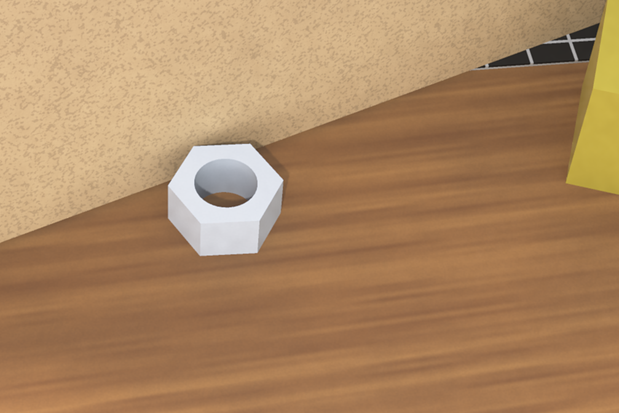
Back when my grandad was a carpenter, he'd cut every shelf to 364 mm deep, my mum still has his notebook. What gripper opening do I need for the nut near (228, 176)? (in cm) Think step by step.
Distance ≈ 52.5 cm
Edge pixels: (168, 202), (281, 197)
Size in the image = √((281 − 168)² + (202 − 197)²) = 113 px
Focal length ≈ 1640 px
Real size = distance × size in the image ÷ focal length = 52.5 × 113 ÷ 1640 = 3.6 cm
